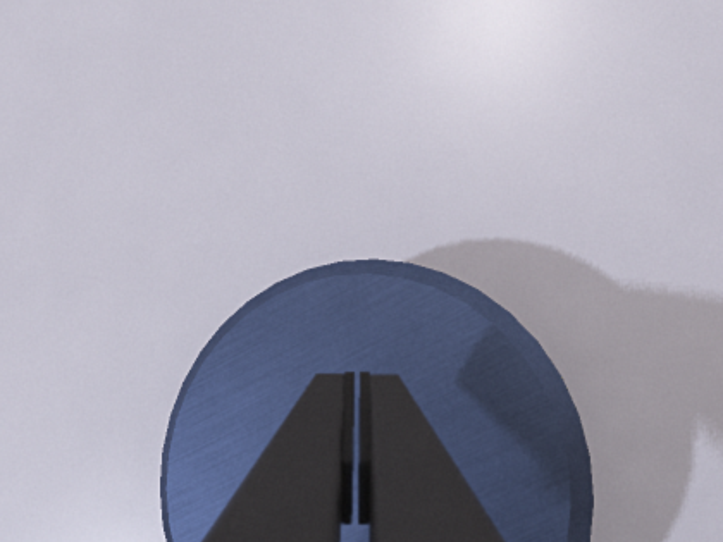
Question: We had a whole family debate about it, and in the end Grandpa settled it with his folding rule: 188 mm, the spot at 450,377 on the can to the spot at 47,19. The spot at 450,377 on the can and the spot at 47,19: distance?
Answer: 188 mm

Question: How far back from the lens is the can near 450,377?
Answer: 113 mm

